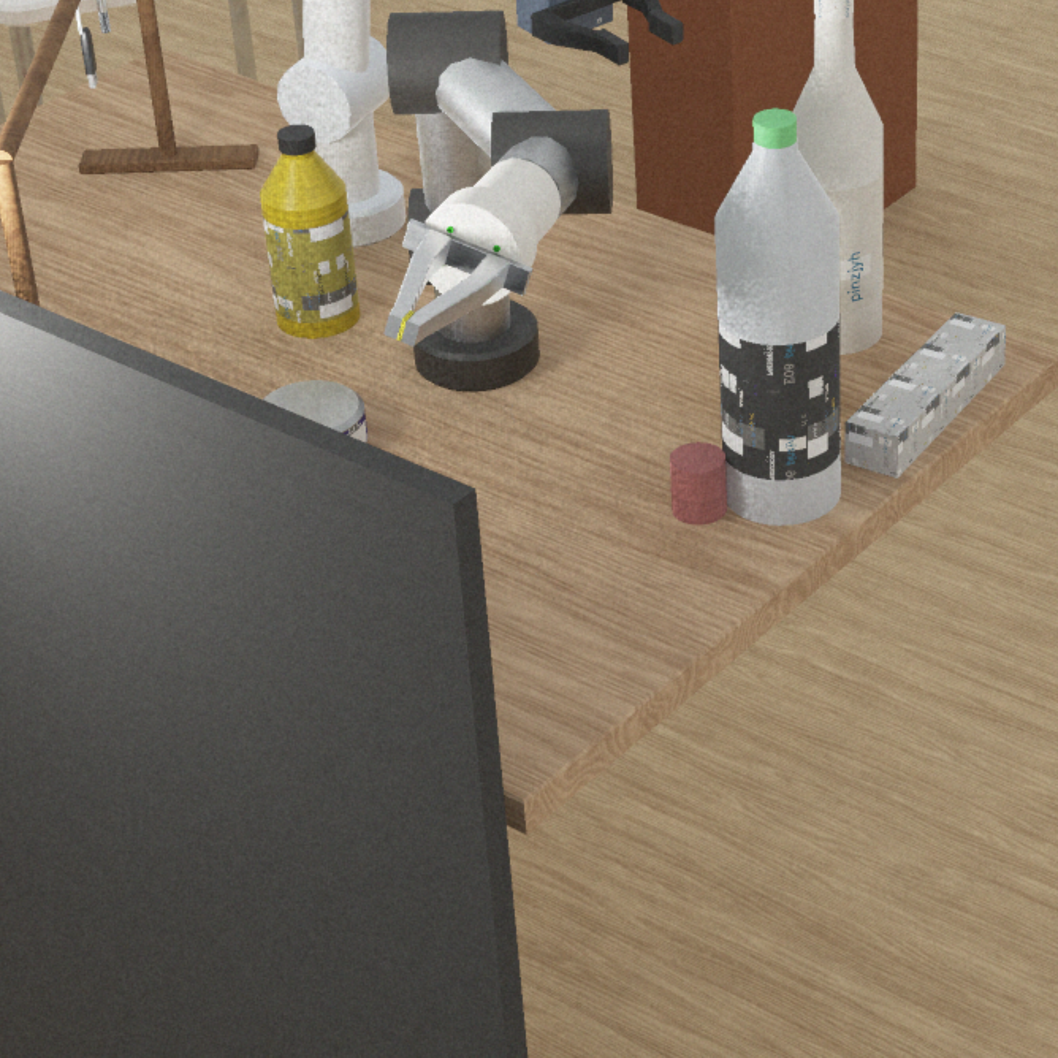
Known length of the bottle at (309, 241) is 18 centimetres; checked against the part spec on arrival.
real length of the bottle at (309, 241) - 18 centimetres.
